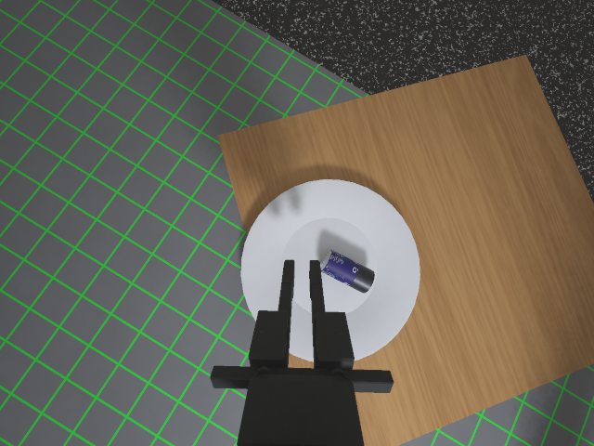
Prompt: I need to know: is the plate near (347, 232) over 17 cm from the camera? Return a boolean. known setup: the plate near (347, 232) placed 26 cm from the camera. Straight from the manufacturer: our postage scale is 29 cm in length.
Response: true

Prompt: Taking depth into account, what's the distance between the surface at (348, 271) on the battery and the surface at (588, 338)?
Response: 33 cm

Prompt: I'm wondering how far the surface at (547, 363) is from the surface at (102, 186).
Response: 58 cm

